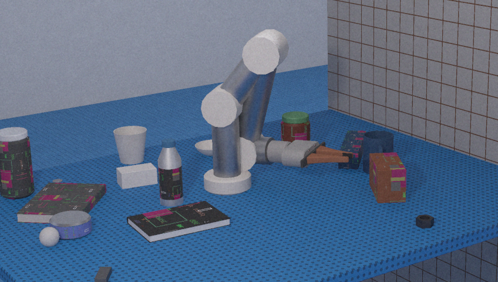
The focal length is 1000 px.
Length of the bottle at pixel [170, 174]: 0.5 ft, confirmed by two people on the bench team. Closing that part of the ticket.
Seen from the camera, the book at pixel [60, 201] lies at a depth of 7.3 ft.
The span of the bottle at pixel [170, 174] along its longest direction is 0.5 ft.
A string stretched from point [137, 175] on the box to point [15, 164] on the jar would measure 0.9 ft.
